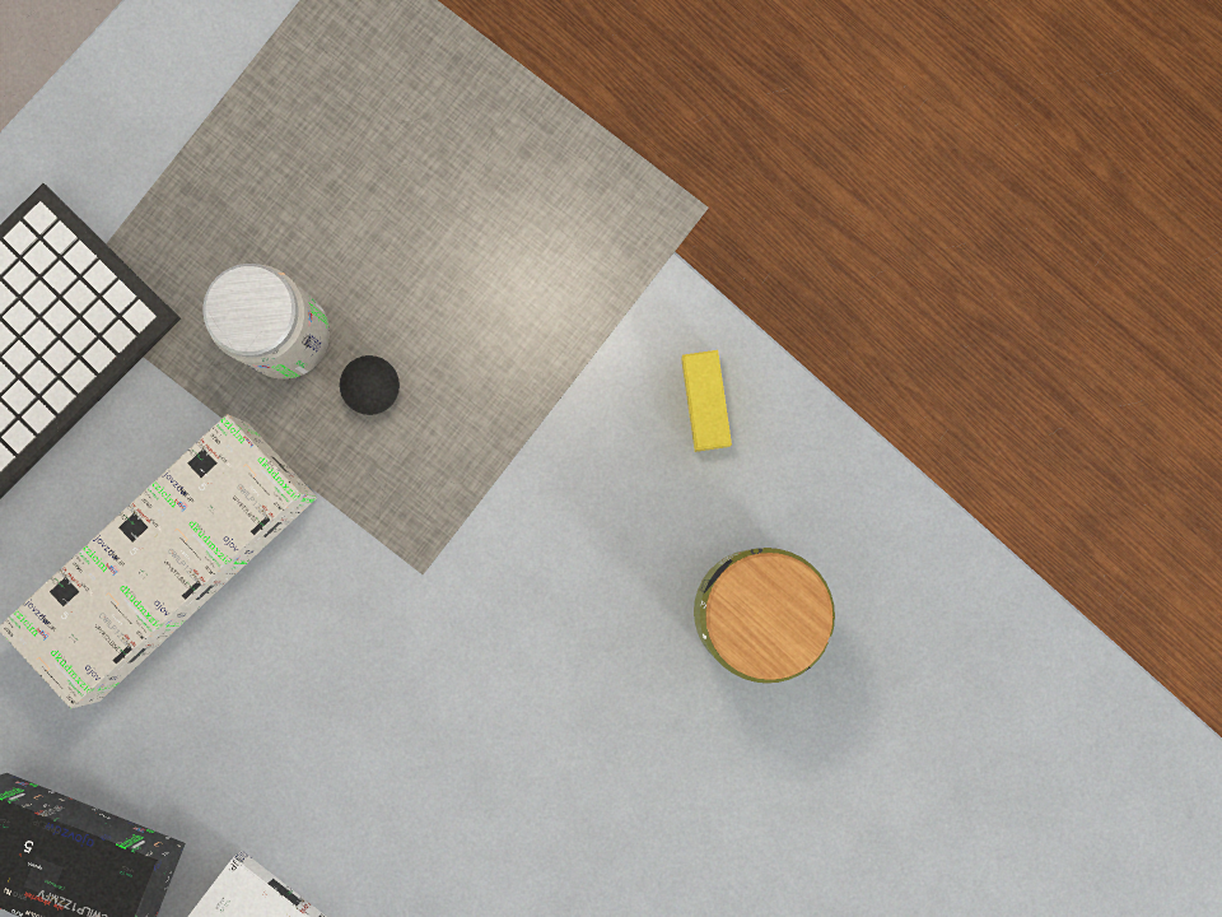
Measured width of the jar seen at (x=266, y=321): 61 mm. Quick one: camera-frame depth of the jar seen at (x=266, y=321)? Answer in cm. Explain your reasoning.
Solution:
Real size ≈ 6.1 cm (as stated)
Opposite edges: (243, 363), (289, 278)
Size in pixels = sqrt((289 - 243)^2 + (363 - 278)^2) = 97 px
Focal length ≈ 1890 px
Distance from the camera = focal length * real size / size in pixels = 1890 * 6.1 / 97 = 118.9 cm
